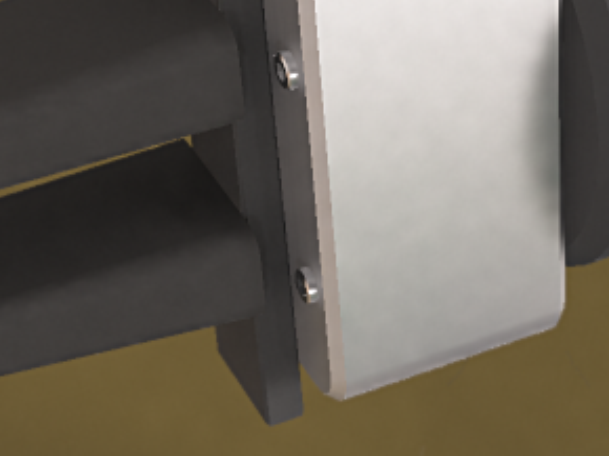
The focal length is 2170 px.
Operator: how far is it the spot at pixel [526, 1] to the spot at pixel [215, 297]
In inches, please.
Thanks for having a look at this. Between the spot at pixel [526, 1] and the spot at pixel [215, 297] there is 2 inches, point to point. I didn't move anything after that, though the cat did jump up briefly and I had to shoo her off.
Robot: 2 inches
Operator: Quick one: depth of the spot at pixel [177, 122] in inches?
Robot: 10 inches
